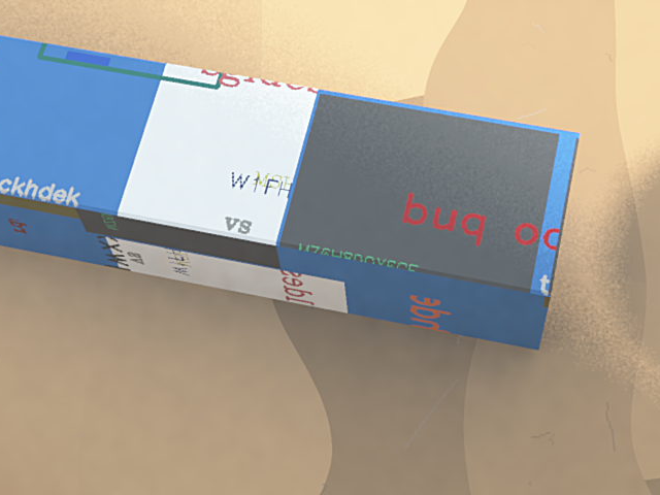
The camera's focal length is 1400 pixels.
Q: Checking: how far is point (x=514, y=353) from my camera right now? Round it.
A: 15 inches.
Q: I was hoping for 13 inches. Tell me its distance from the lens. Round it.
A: 15 inches.
